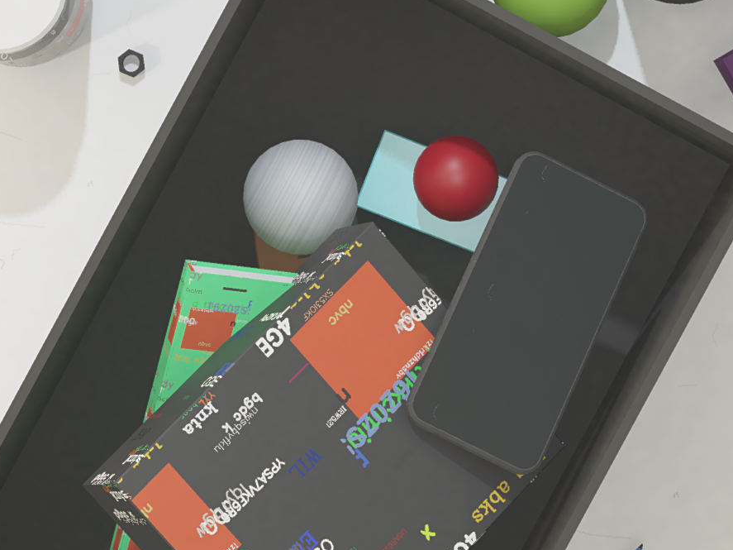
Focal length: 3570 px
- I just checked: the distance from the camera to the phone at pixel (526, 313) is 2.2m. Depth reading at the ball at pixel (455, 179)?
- Roughly 2.28m.
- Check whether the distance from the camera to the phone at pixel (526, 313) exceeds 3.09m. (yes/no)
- No.
